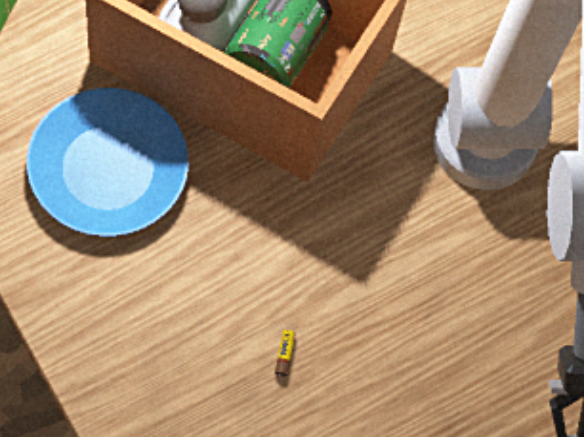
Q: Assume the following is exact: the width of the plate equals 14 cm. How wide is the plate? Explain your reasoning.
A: True size ≈ 14.0 cm (given)
There's nothing to calculate: the width is 14.0 cm.
